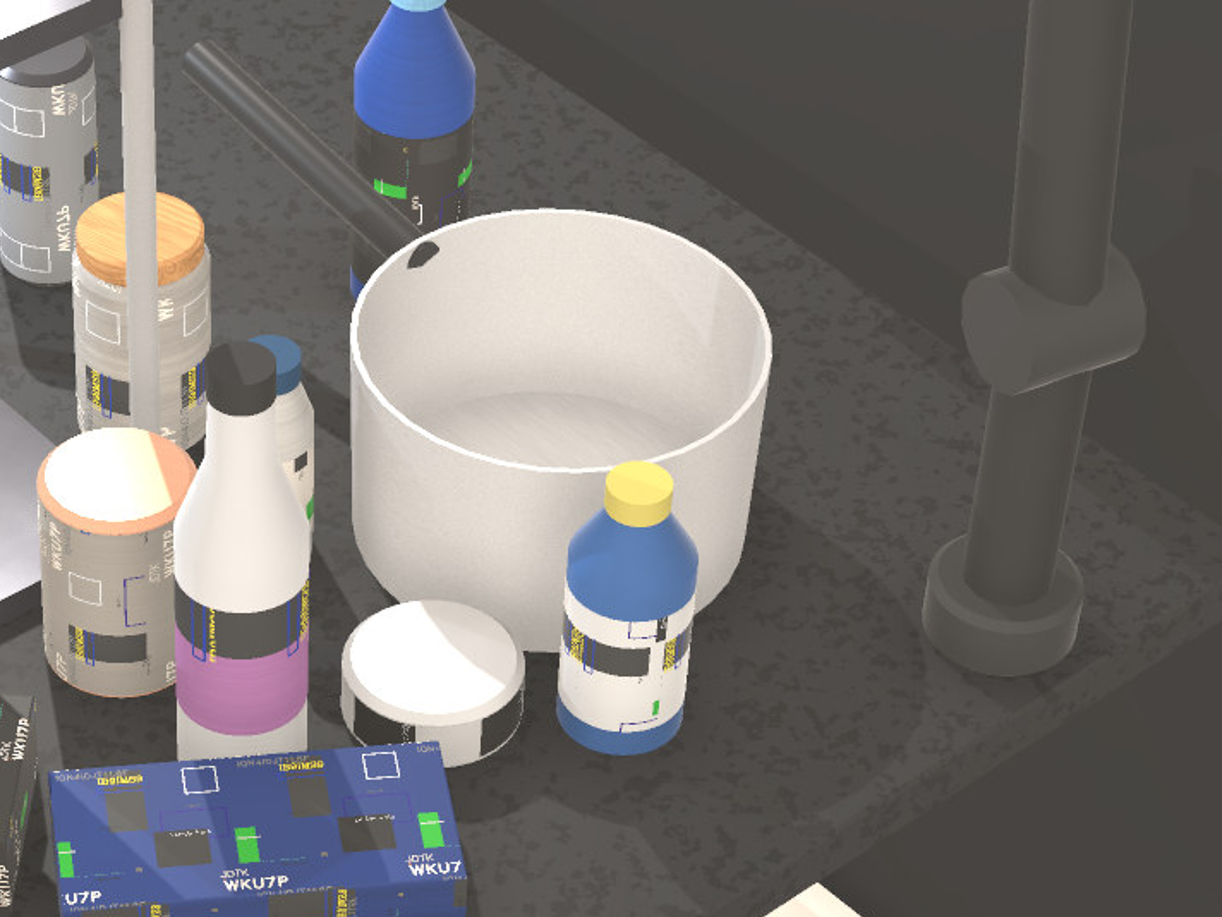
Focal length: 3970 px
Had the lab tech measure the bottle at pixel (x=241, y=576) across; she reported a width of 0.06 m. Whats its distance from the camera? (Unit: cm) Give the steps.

Actual size ≈ 6.0 cm (your figure)
Endpoints: (174, 550), (308, 550)
Size in pixels = 308 - 174 = 134 px
Depth = focal length · actual size / size in pixels = 3970 · 6.0 / 134 = 177.8 cm
